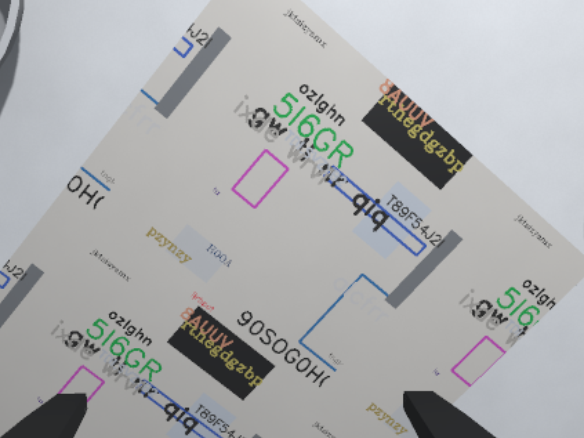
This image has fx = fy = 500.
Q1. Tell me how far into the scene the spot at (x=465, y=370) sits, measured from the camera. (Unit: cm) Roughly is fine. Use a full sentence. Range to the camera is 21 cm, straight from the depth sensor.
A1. Along the camera's viewing axis, the spot at (x=465, y=370) is 21 cm out.

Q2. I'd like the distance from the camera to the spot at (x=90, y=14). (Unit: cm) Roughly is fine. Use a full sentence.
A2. The depth of the spot at (x=90, y=14) is 17 cm.

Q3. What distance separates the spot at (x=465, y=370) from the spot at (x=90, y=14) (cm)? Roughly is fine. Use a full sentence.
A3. From the spot at (x=465, y=370) to the spot at (x=90, y=14) it is 20 cm.

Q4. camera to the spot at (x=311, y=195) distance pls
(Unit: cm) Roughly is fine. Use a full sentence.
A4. The camera sees the spot at (x=311, y=195) at a depth of 19 cm.

